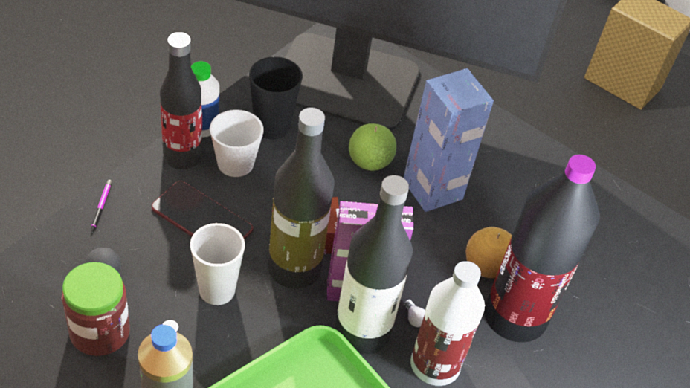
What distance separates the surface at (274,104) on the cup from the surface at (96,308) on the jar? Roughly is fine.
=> 45 cm
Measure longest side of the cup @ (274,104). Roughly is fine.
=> 13 cm
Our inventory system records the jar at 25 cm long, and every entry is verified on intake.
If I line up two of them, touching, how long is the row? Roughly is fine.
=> 50 cm
